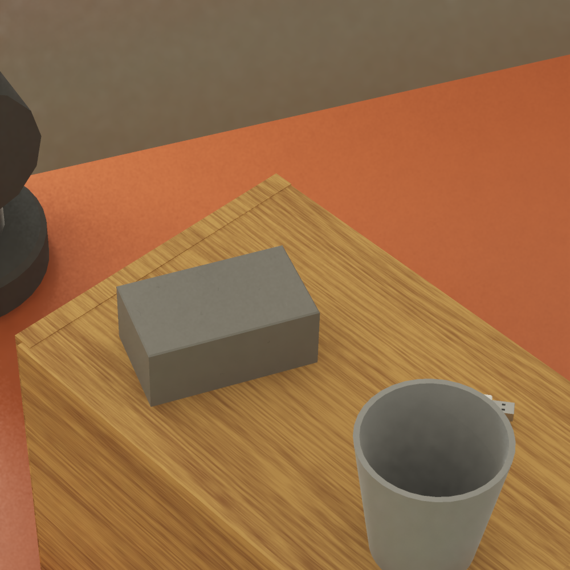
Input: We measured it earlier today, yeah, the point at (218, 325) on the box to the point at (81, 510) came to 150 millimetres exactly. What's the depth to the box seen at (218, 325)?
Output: 939 millimetres
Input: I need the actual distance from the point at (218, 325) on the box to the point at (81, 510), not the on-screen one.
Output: 150 millimetres
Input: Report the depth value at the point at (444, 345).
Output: 984 millimetres
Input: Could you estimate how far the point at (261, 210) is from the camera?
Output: 1054 millimetres
